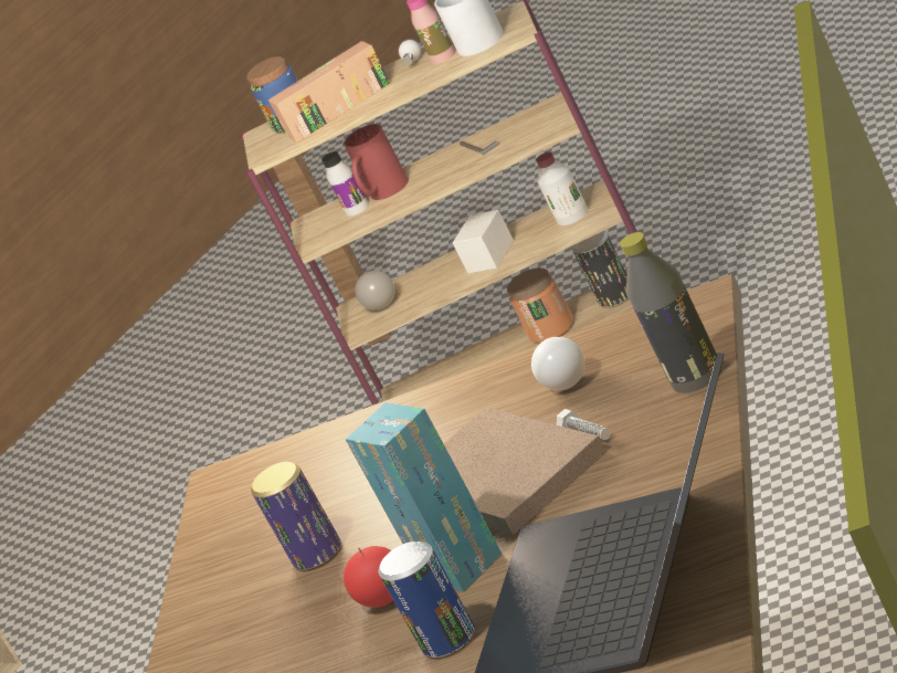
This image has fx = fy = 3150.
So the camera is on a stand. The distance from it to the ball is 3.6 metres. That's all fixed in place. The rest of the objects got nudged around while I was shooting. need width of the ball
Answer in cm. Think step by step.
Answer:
Distance = 360.0 cm (your figure)
Opposite edges: (531, 363), (584, 363)
Apparent span = 584 - 531 = 53 px
Physical span = distance * apparent span / focal length = 360.0 * 53 / 3150 = 6.1 cm
